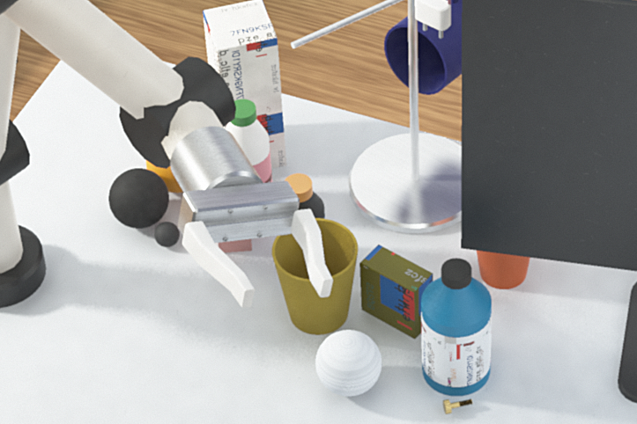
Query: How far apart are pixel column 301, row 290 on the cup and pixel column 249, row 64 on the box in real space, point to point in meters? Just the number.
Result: 0.27
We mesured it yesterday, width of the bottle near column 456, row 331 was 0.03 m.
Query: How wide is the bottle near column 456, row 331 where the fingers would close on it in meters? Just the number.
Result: 0.03
